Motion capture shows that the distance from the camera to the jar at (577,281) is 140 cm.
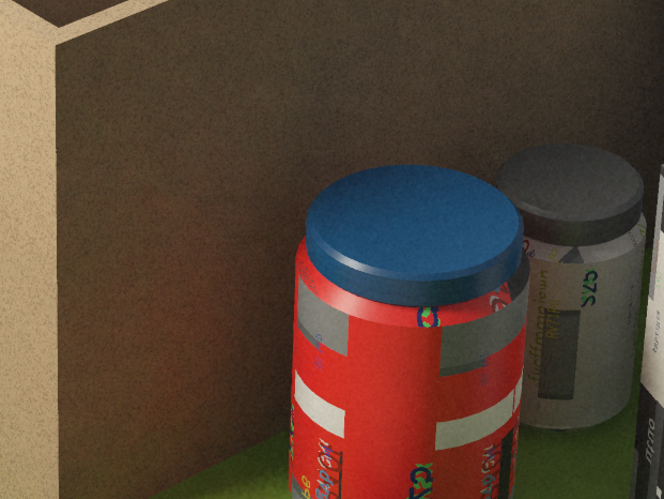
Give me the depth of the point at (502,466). 137 cm.
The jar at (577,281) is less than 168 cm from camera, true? Yes
